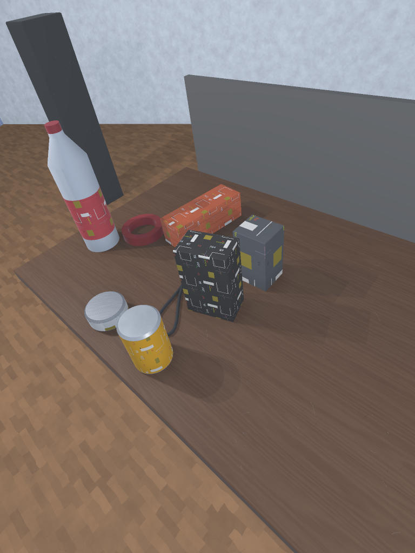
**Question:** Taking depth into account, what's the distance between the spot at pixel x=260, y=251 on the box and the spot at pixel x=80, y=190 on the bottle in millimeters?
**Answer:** 428 millimeters

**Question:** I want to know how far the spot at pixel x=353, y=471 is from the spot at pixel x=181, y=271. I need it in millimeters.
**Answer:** 399 millimeters

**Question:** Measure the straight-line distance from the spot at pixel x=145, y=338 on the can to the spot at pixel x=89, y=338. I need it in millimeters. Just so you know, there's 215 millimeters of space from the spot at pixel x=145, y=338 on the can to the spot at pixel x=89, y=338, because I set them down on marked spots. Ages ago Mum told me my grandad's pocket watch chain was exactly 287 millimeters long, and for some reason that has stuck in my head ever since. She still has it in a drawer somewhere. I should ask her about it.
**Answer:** 215 millimeters

